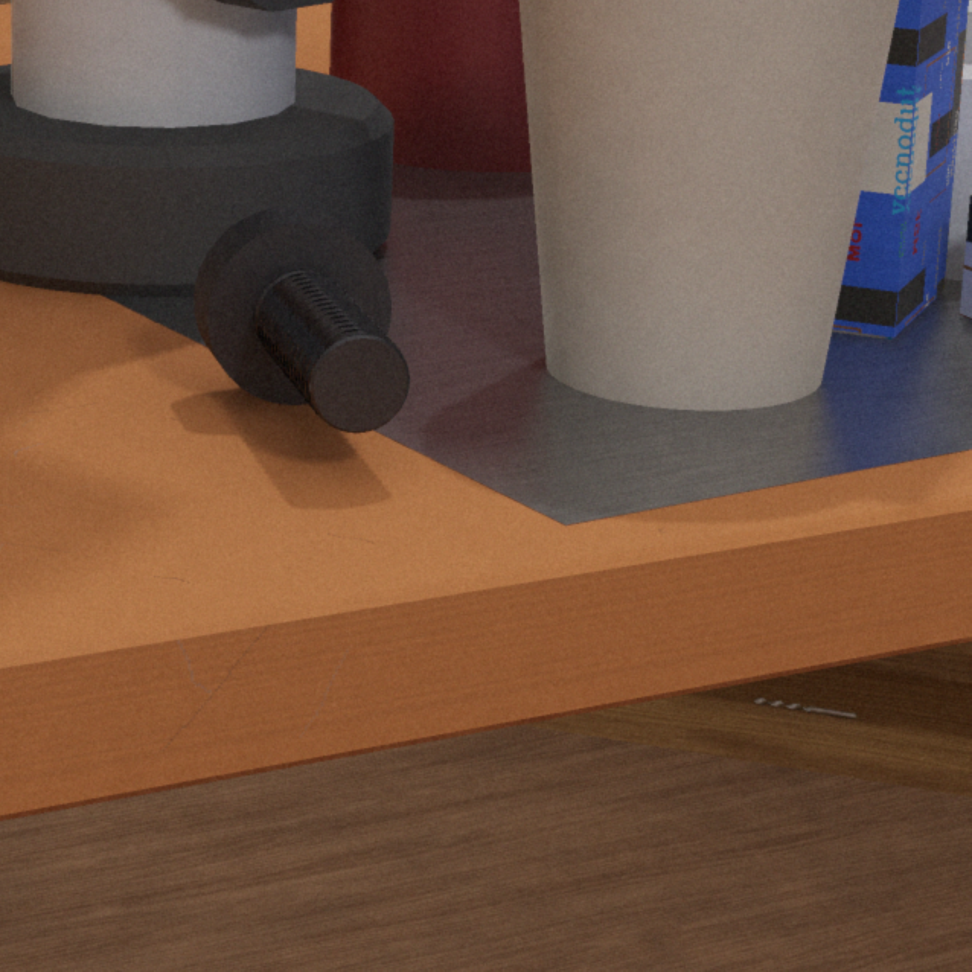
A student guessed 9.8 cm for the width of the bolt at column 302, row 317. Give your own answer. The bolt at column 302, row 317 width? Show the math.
Depth ≈ 63.7 cm
Endpoints: (245, 389), (374, 259)
Size in pixels = √((374 - 245)² + (389 - 259)²) = 183 px
Focal length ≈ 3160 px
Real size = depth × size in pixels / focal length = 63.7 × 183 / 3160 = 3.7 cm
